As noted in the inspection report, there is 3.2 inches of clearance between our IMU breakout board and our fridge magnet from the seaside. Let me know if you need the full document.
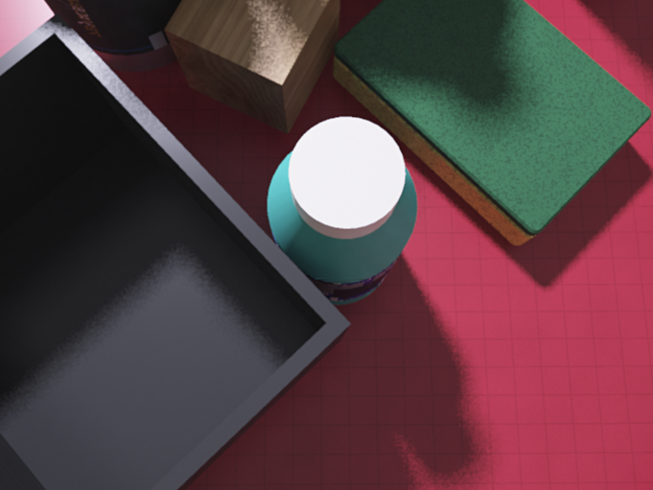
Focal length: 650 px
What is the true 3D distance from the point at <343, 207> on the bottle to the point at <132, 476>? 5.9 inches.
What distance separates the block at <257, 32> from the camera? 9.3 inches.
